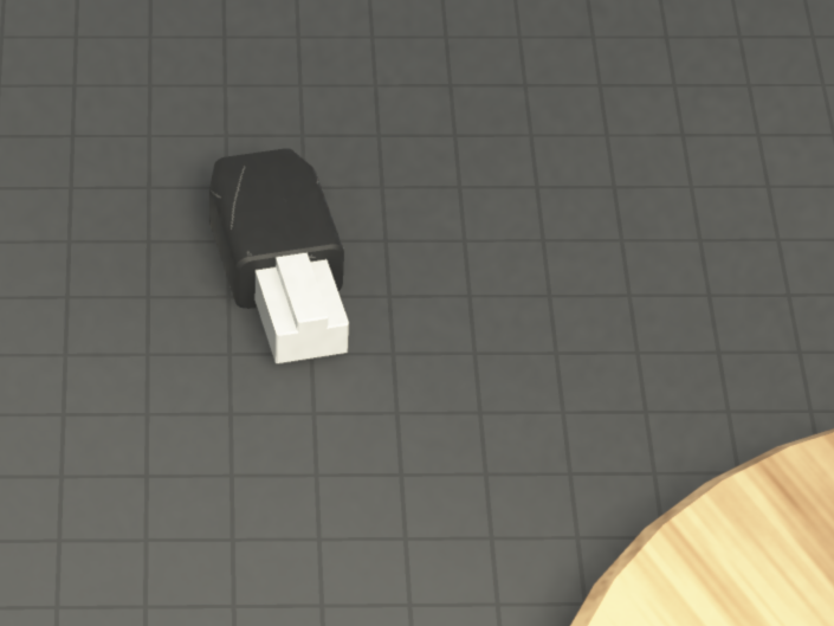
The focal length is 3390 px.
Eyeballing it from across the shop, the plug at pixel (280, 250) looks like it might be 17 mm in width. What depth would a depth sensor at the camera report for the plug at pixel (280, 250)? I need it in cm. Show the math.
Physical size: about 1.9 cm
Endpoints: (225, 273), (338, 237)
Size in the image = sqrt((338 - 225)^2 + (273 - 237)^2) = 119 px
Distance = focal length * physical size / size in the image = 3390 * 1.9 / 119 = 54.1 cm
